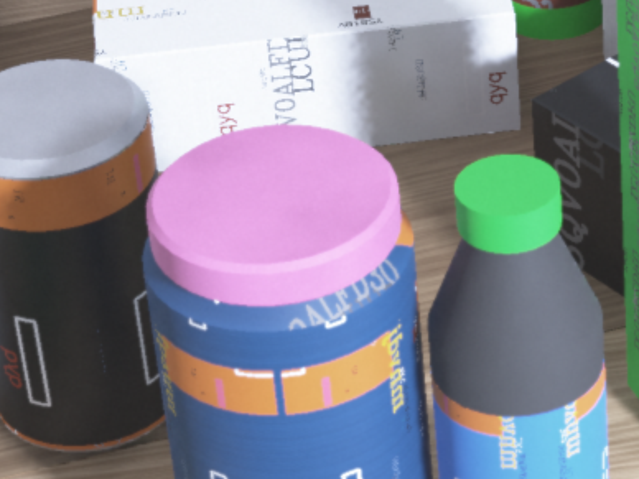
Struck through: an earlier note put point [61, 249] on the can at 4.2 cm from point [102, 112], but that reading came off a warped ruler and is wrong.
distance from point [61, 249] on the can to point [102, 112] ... 4.6 cm
